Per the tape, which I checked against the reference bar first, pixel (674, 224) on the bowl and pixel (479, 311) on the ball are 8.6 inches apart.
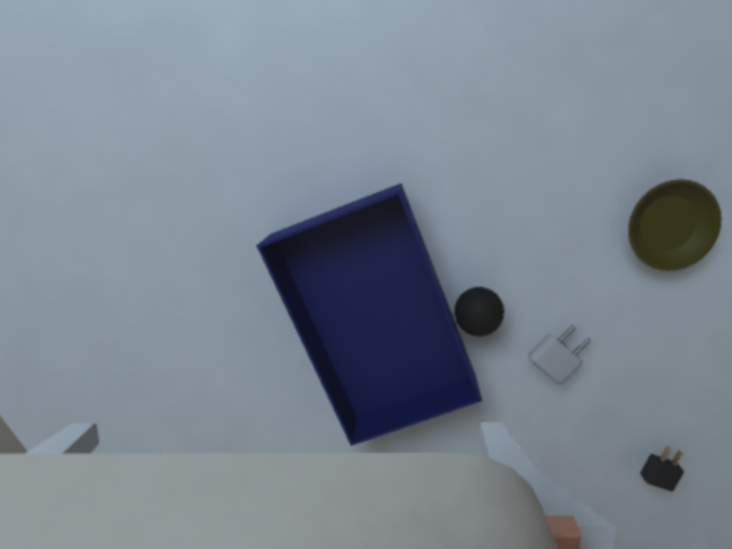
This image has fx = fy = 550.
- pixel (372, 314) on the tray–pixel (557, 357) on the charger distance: 7.8 inches.
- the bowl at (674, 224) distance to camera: 21 inches.
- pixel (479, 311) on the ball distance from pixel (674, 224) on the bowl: 8.6 inches.
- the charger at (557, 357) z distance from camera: 22.3 inches.
